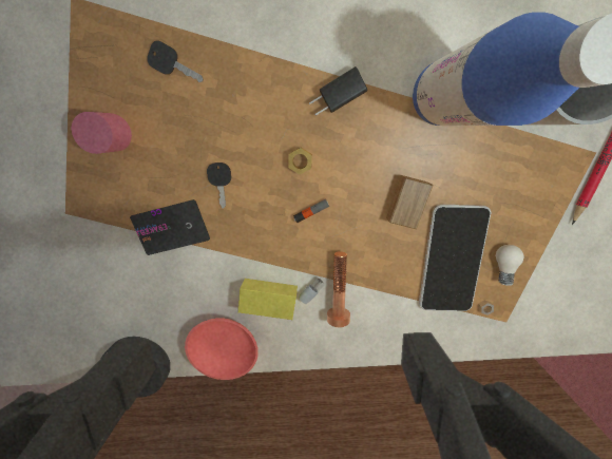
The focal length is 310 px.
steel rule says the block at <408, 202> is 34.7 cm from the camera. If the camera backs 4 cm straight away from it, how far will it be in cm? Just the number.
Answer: 38.7
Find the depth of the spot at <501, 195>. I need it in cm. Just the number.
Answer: 36.2
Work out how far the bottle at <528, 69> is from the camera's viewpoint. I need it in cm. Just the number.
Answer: 16.9
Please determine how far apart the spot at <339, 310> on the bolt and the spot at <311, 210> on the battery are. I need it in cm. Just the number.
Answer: 13.3
